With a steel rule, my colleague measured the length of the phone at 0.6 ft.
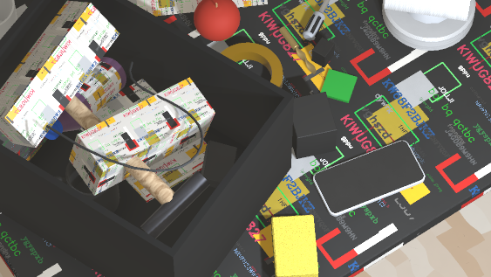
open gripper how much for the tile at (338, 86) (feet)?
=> 0.2 ft
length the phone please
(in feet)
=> 0.6 ft
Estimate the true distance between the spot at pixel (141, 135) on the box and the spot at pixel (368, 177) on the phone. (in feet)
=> 1.4 ft
